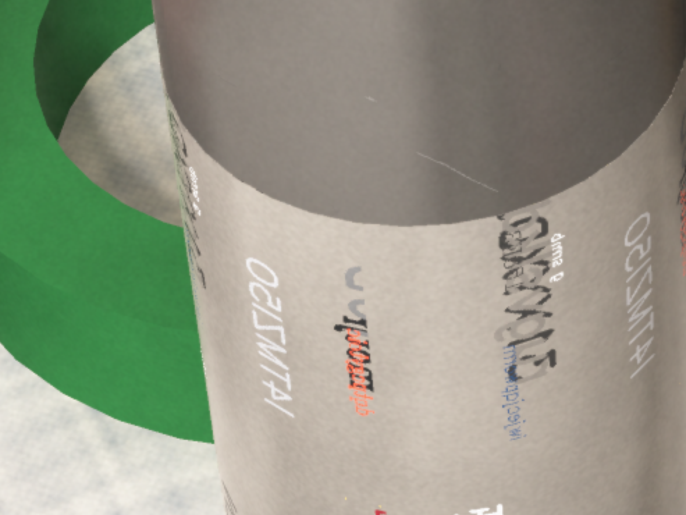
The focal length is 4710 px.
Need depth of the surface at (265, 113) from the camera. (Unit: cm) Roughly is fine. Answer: 52 cm
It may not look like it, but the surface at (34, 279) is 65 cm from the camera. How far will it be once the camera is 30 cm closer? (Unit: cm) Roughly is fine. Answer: 35 cm
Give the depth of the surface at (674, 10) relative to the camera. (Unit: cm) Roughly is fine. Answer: 53 cm
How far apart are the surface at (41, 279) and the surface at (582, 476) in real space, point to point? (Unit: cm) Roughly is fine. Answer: 11 cm
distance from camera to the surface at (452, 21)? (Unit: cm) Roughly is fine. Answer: 51 cm
